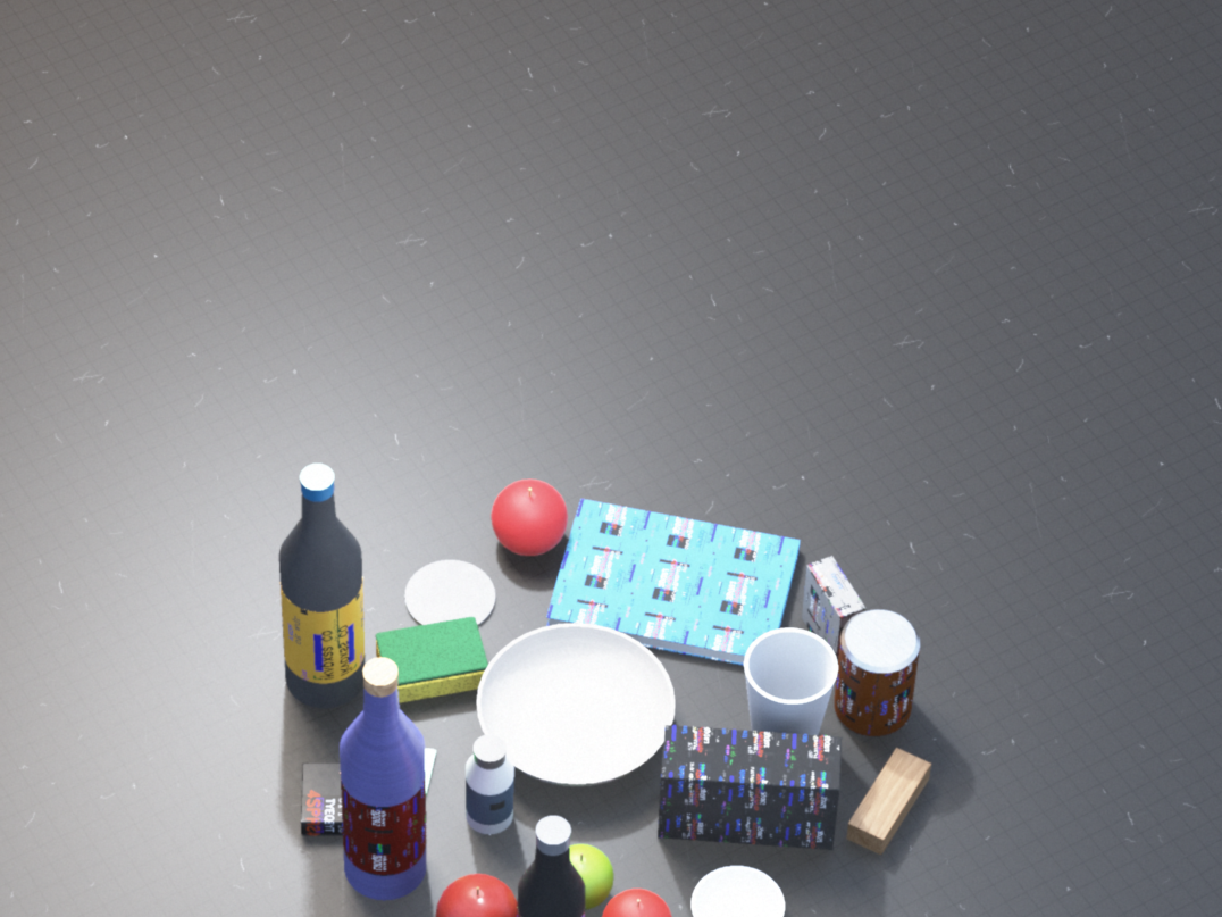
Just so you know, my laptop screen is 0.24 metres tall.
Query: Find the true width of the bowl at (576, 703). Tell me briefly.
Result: Maybe 0.18 metres.
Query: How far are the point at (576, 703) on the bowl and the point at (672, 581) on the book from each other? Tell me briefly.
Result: 0.17 metres or so.
